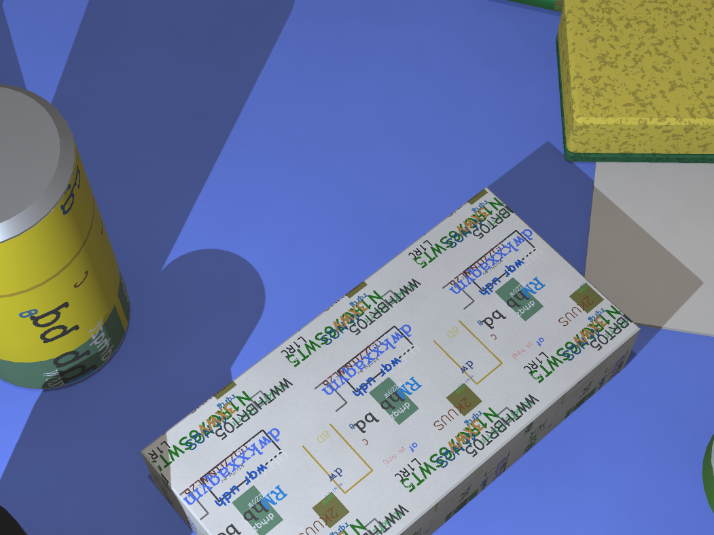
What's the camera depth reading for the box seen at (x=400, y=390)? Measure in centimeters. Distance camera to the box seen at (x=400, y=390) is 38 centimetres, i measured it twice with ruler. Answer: 38 centimetres.
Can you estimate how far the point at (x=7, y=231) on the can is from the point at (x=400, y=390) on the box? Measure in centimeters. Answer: 12.5 centimetres.
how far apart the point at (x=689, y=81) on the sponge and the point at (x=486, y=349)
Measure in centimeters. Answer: 13 centimetres.
